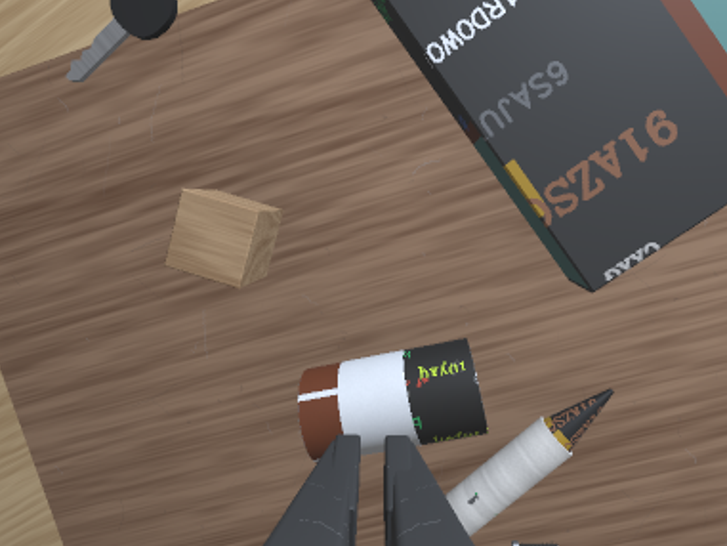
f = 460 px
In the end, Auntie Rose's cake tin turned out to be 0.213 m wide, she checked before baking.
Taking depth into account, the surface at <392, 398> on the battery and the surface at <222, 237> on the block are 0.078 m apart.
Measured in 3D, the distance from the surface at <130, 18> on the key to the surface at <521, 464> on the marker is 0.22 m.
